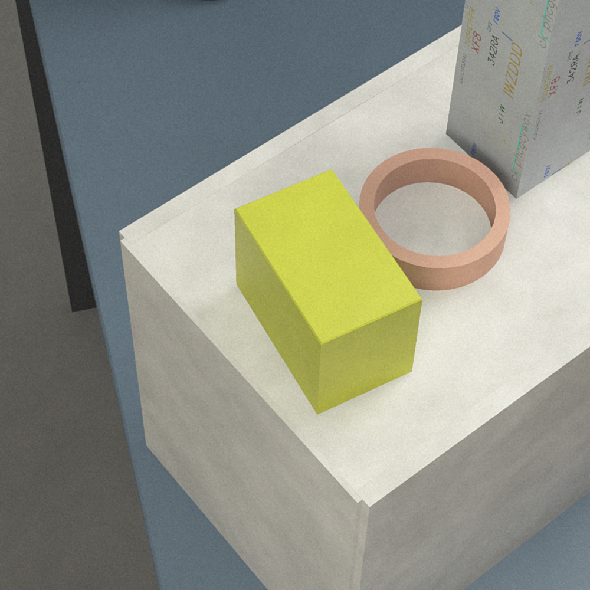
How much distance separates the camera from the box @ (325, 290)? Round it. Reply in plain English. Somewhere near 88 cm.
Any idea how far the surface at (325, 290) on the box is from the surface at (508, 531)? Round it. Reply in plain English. 33 cm or so.
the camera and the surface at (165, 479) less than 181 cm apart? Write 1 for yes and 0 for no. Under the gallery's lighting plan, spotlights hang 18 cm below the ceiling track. 1
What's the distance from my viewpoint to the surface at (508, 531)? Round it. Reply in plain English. Roughly 113 cm from the viewpoint.
